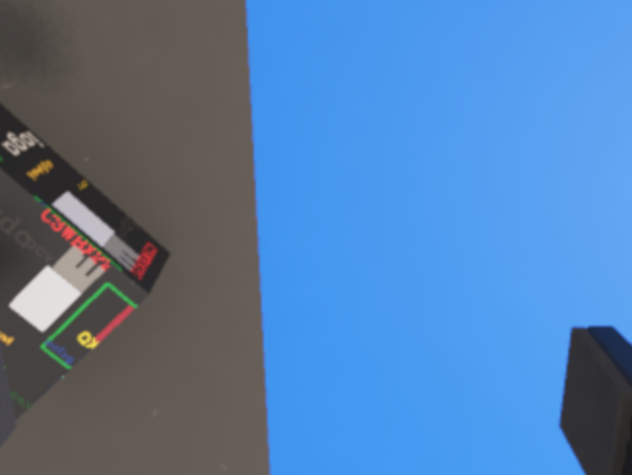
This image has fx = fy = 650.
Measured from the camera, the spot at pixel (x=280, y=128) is 0.244 m away.
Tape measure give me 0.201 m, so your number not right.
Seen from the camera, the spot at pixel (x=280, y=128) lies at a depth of 0.201 m.
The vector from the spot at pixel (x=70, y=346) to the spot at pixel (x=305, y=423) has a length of 0.092 m.
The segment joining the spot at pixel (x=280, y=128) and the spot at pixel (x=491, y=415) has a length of 0.132 m.
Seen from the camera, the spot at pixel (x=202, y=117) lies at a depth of 0.199 m.
